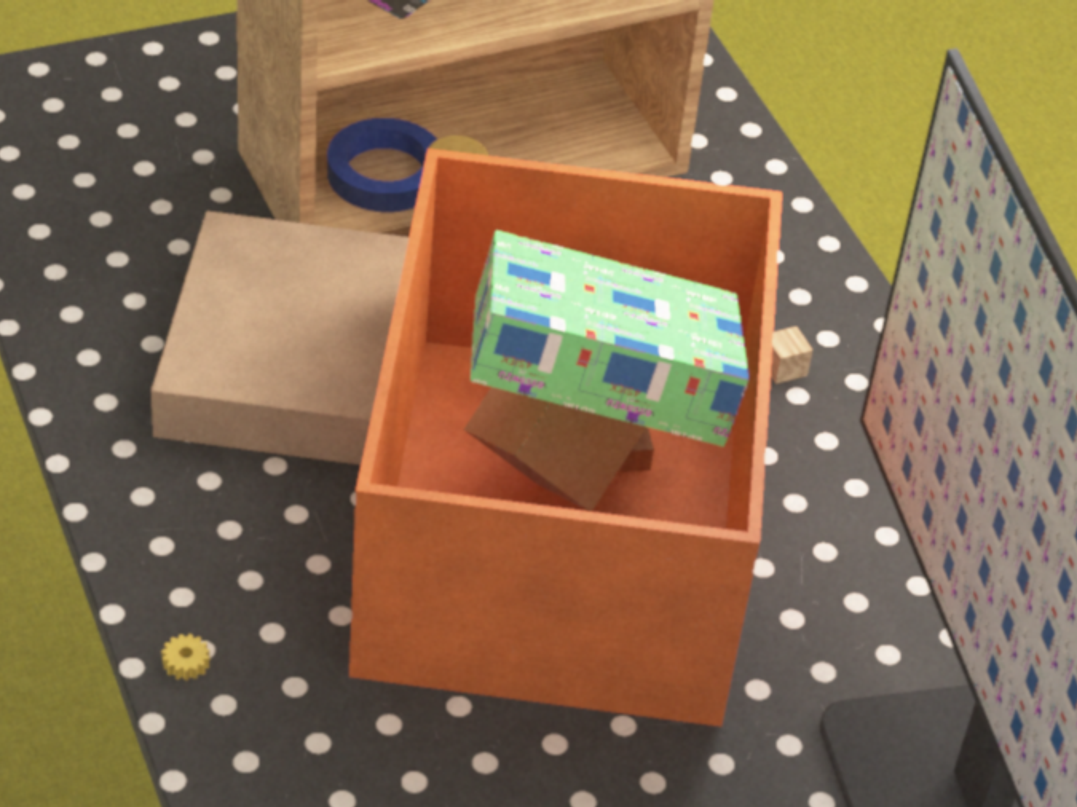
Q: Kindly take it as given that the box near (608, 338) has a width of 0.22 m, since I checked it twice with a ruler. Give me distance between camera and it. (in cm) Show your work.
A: Physical size = 22.0 cm (your figure)
Edges: (475, 303), (747, 375)
Size in the image = √((747 − 475)² + (375 − 303)²) = 281 px
Focal length ≈ 2610 px
Depth = focal length × physical size ÷ size in the image = 2610 × 22.0 ÷ 281 = 204.3 cm
